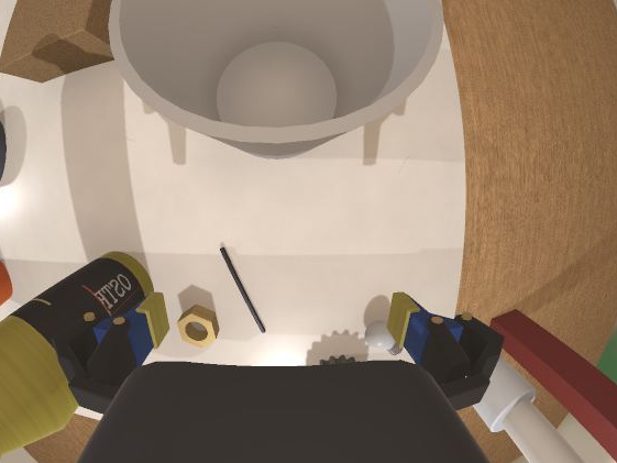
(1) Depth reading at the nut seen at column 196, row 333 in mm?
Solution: 174 mm
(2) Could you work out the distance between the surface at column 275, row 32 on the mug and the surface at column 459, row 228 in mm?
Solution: 182 mm
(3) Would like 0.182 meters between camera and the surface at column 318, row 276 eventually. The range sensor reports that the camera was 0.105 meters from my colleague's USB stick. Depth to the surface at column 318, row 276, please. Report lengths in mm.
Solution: 179 mm
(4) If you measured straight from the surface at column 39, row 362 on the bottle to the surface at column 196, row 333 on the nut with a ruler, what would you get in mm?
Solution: 121 mm
